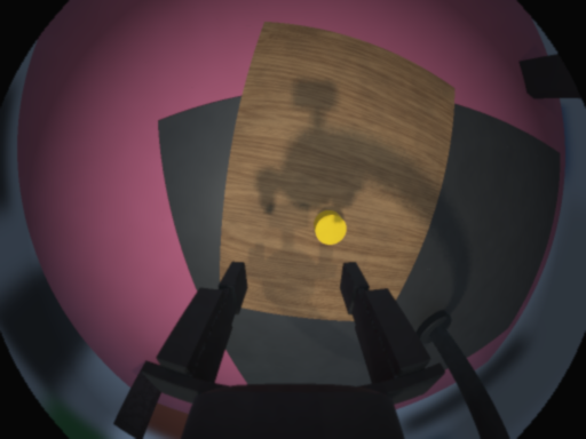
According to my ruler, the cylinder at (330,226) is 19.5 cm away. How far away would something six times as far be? 117 cm.
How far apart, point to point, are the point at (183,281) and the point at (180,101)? 94 cm.
